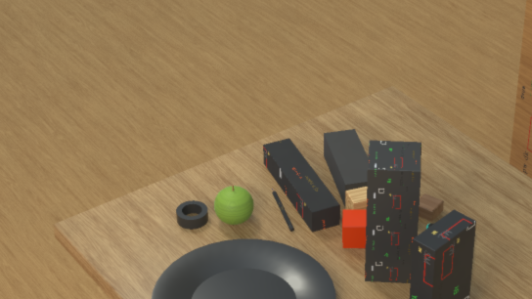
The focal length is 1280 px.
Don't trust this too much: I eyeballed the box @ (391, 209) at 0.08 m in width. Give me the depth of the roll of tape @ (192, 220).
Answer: About 1.99 m from the camera.
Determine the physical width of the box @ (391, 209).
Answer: 0.07 m
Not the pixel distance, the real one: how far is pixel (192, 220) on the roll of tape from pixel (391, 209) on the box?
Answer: approx 0.35 m
